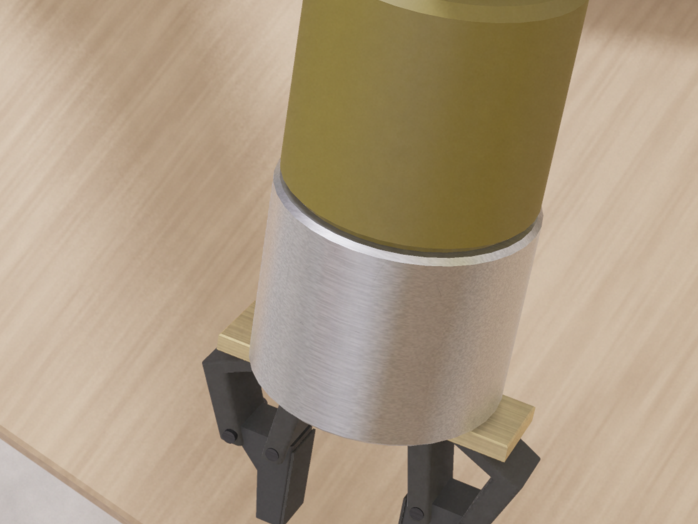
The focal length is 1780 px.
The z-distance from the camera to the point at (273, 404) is 70.3 centimetres.
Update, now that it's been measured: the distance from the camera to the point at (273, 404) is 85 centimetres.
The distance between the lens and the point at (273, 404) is 85 centimetres.
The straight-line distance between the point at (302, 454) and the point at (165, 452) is 18.6 centimetres.
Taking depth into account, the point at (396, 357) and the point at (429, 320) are 1.7 centimetres apart.
